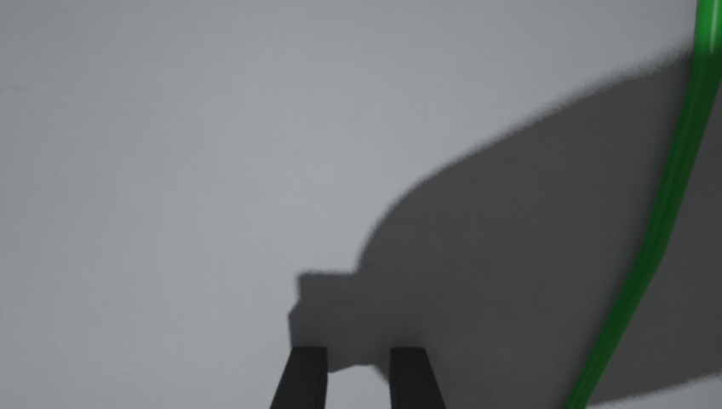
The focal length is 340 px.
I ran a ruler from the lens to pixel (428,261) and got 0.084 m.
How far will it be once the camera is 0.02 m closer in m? 0.064
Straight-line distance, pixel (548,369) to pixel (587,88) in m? 0.075
